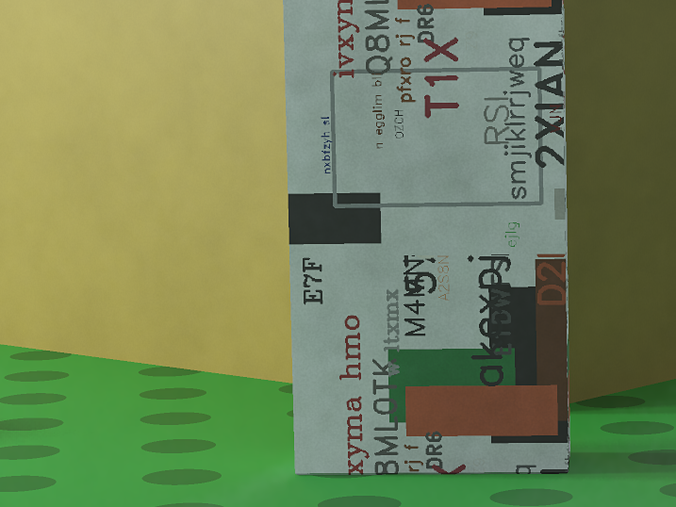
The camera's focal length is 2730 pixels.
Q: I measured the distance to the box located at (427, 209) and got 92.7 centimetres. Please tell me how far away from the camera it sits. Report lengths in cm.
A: 92.7
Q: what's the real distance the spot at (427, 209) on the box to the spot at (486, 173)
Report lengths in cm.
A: 2.4
